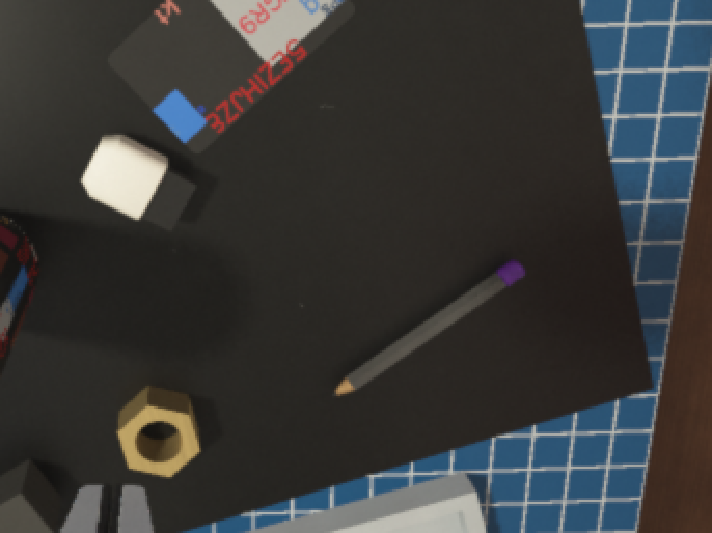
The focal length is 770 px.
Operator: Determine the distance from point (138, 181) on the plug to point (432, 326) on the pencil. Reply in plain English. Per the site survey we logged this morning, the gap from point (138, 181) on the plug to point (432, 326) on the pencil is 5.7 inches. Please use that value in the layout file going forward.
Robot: 5.7 inches
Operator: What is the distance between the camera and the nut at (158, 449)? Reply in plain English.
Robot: 13.6 inches from the camera.
